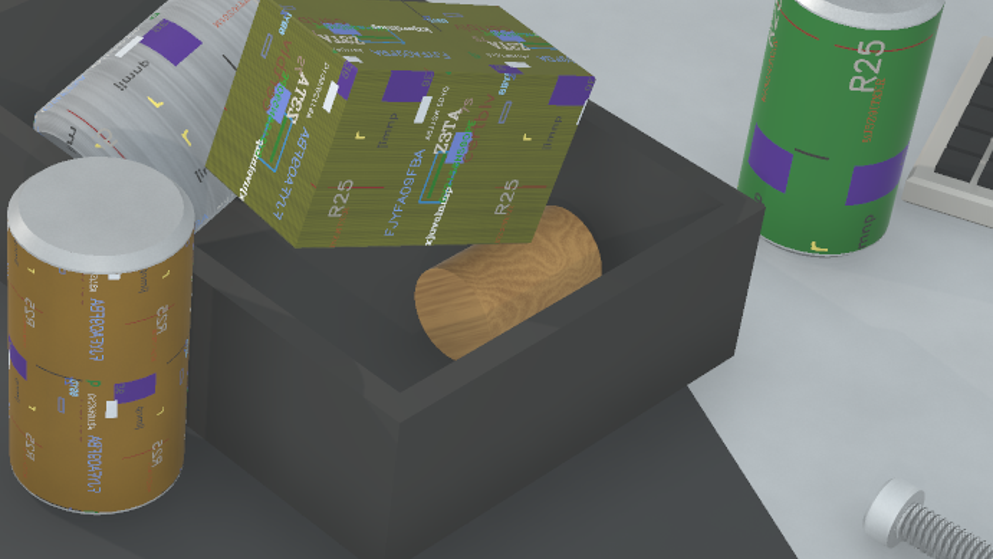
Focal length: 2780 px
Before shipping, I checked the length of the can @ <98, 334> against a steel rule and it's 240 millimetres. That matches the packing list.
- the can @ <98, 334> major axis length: 240 millimetres
